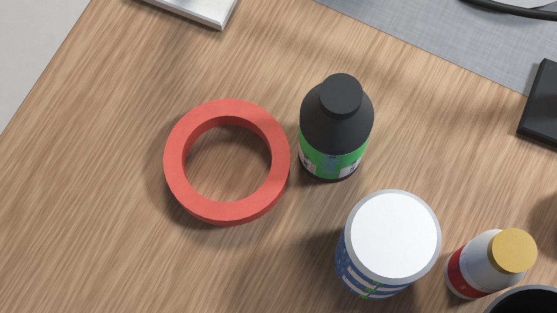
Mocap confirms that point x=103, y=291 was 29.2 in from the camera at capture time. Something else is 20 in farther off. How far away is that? 49.2 in.
